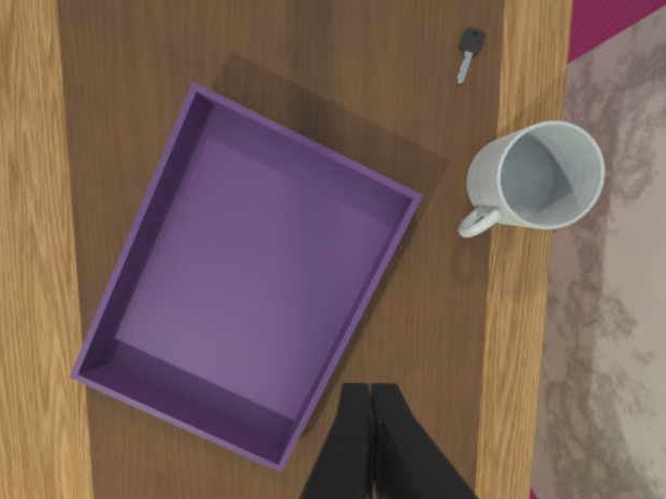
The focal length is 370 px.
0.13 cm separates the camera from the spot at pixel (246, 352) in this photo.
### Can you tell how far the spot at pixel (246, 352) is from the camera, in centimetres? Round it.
It looks closer to 41 cm, so I'd double-check that 0.13 cm.

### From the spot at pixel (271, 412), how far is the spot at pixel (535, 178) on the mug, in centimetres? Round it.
38 cm

